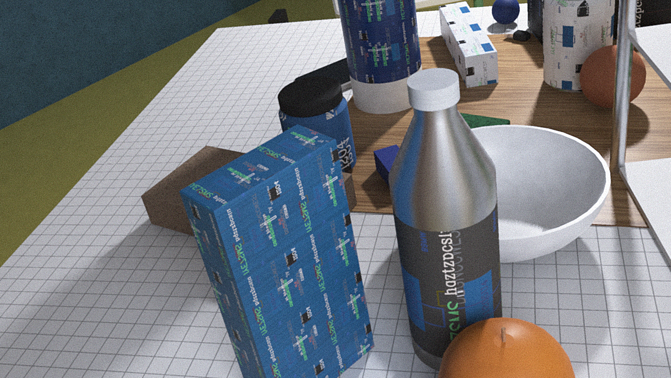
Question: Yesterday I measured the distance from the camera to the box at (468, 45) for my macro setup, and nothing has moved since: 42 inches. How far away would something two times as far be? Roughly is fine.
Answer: 84 inches

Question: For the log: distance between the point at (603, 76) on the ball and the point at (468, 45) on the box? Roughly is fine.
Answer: approx. 9 inches

